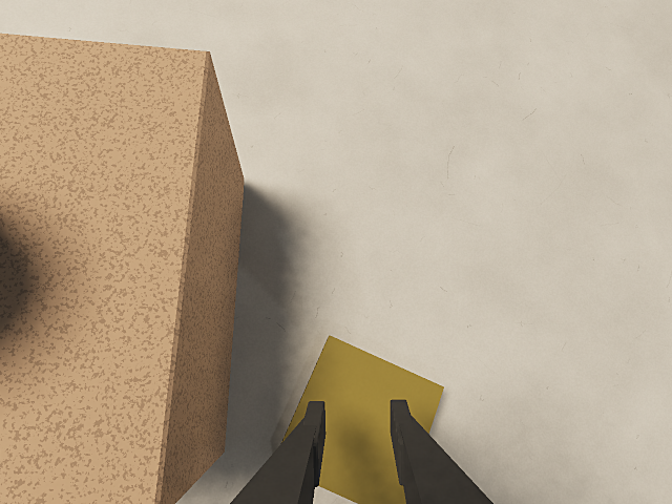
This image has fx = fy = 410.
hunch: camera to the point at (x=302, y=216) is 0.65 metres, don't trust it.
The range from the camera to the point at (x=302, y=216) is 0.19 metres.
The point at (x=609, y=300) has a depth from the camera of 0.19 metres.
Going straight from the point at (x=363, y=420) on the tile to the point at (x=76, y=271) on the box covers 0.11 metres.
